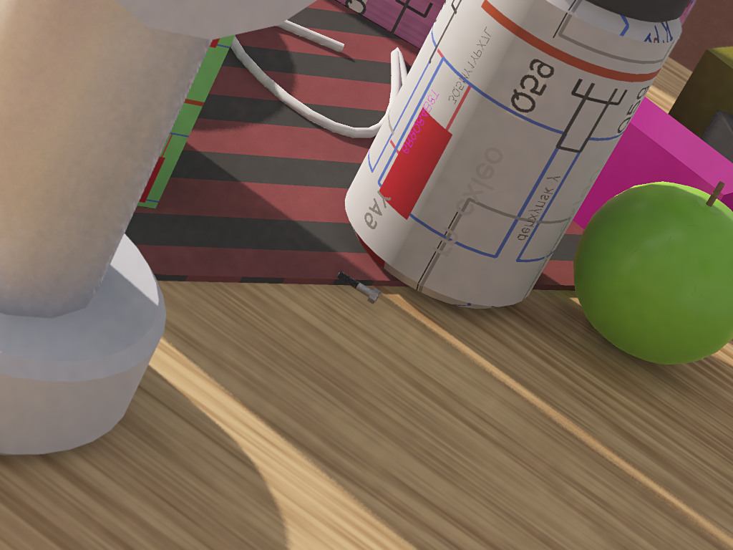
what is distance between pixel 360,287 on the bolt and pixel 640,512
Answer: 0.127 m.
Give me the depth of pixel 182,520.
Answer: 0.578 m.
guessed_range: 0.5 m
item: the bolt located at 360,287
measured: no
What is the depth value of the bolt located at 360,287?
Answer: 0.722 m.
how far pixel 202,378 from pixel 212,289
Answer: 0.054 m.
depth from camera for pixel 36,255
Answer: 0.551 m.
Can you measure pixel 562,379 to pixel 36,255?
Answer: 0.256 m.
